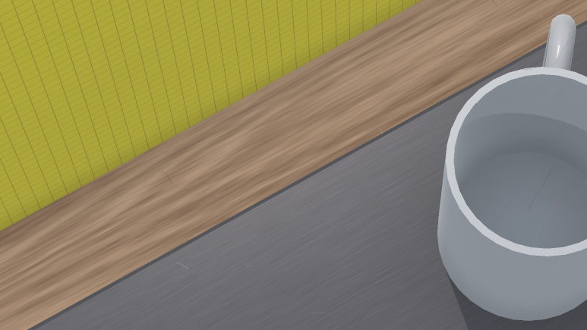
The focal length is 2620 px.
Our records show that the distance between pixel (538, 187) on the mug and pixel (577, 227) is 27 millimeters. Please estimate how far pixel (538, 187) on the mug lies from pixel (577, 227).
Taking depth into account, pixel (538, 187) on the mug and pixel (577, 227) are 27 millimeters apart.

